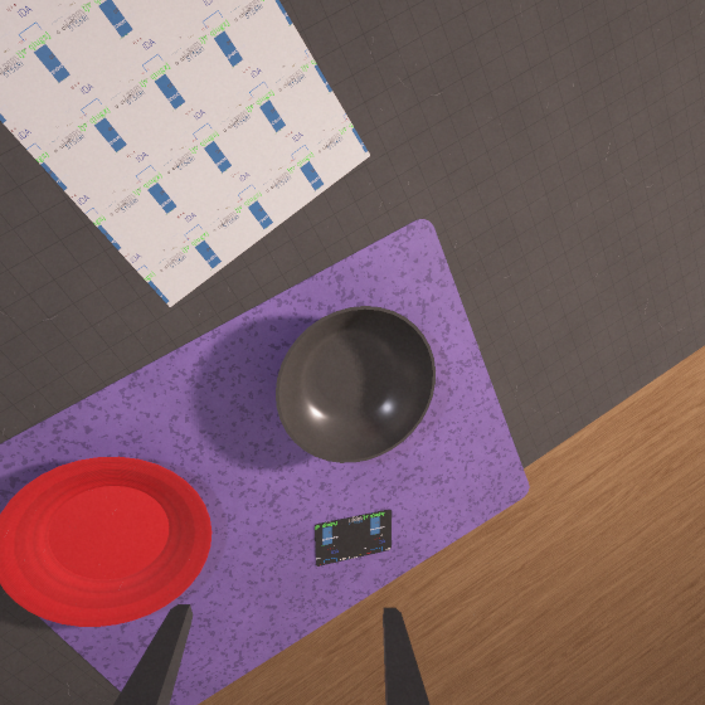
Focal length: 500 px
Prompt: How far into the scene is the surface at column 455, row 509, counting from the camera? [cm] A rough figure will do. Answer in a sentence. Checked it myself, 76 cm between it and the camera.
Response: The z-distance from the camera to the surface at column 455, row 509 is 76 cm.

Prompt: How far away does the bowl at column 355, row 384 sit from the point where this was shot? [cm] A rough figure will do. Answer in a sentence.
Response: The bowl at column 355, row 384 has a depth from the camera of 64 cm.

